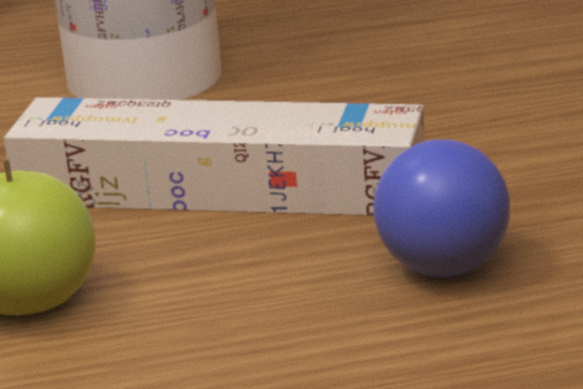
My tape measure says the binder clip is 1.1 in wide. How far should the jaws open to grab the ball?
approximately 2.3 in
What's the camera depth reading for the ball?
approximately 28.9 in
